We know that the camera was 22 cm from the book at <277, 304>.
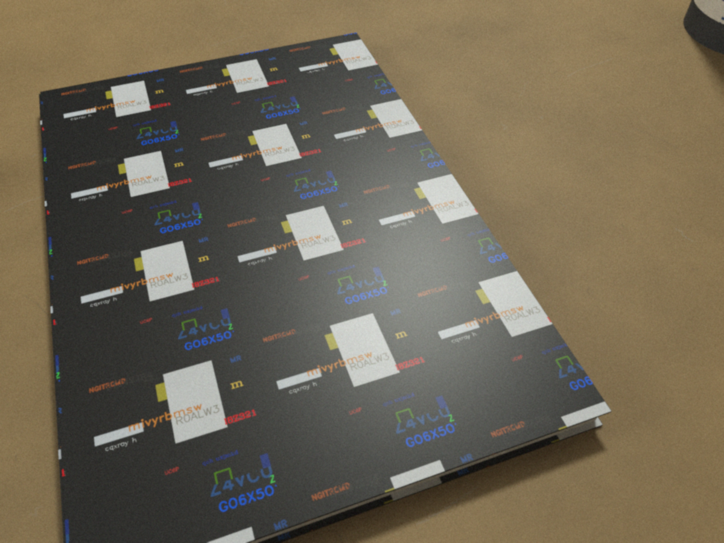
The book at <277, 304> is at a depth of 22 cm.
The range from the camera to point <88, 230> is 24 cm.
